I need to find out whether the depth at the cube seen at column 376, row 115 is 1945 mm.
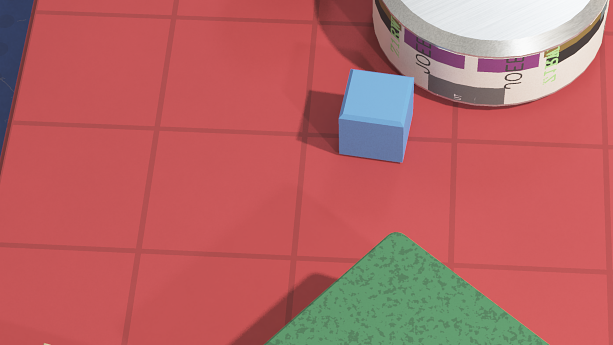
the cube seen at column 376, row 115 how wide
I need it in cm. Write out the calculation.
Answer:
Distance from the camera ≈ 63.3 cm
Edge pixels: (340, 110), (410, 120)
Span in pixels = √((410 - 340)² + (120 - 110)²) = 71 px
Focal length ≈ 1840 px
Actual span = distance from the camera · span in pixels / focal length = 63.3 · 71 / 1840 = 2.4 cm
